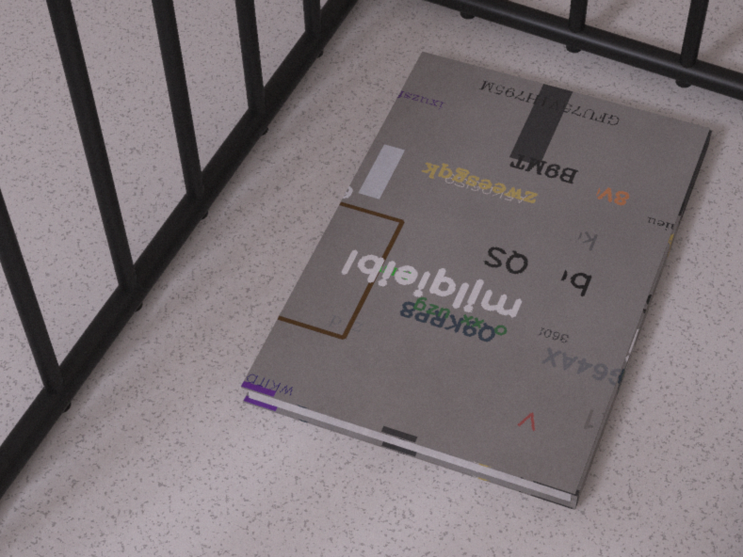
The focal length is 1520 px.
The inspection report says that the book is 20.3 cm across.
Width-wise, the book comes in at 20.3 cm.
